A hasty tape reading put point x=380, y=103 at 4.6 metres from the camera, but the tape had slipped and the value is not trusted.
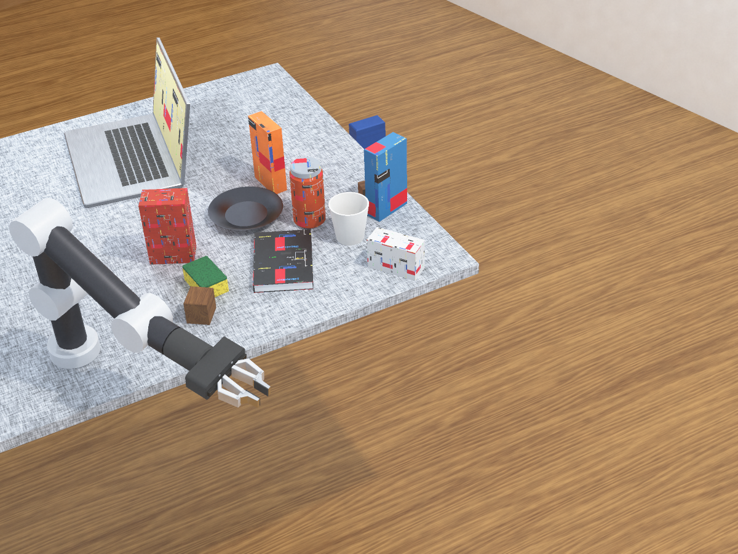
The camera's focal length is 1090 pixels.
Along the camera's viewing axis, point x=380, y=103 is 4.7 metres out.
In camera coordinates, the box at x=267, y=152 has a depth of 2.5 metres.
